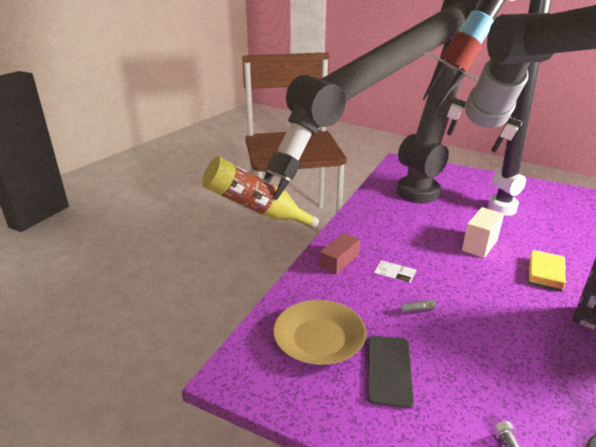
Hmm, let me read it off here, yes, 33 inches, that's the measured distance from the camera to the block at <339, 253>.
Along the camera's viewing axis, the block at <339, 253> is 33 inches out.
